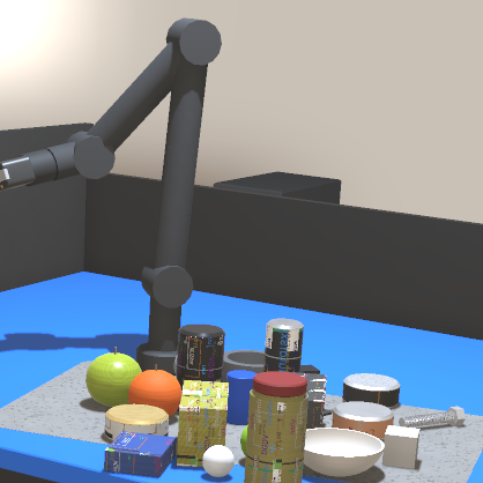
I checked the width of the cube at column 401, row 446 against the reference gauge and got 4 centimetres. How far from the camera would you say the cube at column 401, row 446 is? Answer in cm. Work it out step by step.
Actual size: about 4.0 cm (given)
Edges: (384, 445), (418, 448)
Apparent size = sqrt((418 - 384)^2 + (448 - 445)^2) = 34 px
Focal length: about 1430 px
Distance from the camera = focal length * actual size / apparent size = 1430 * 4.0 / 34 = 168.2 cm
